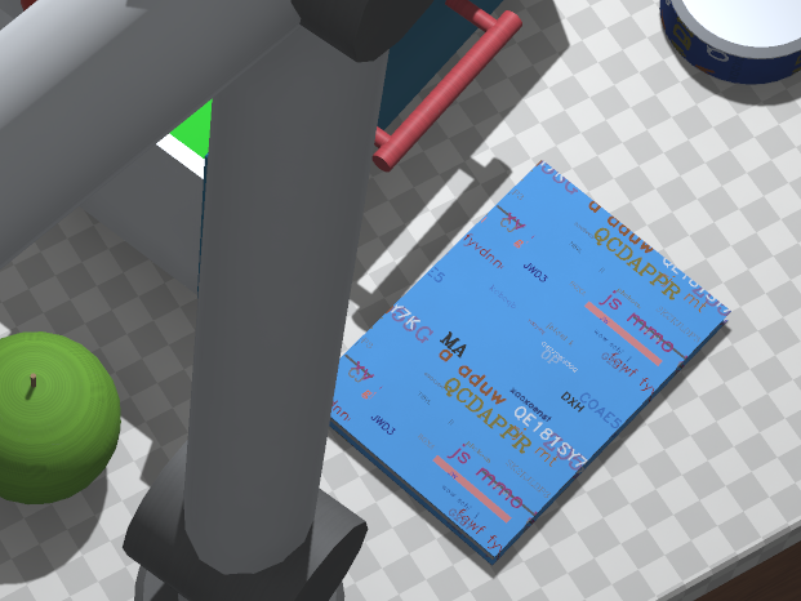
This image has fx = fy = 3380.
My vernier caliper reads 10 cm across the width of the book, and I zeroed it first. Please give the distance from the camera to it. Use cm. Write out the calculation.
Real span ≈ 10.0 cm (as stated)
Edges: (428, 270), (608, 444)
Apparent span = √((608 − 428)² + (444 − 270)²) = 250 px
Depth = focal length × real span ÷ apparent span = 3380 × 10.0 ÷ 250 = 135.2 cm
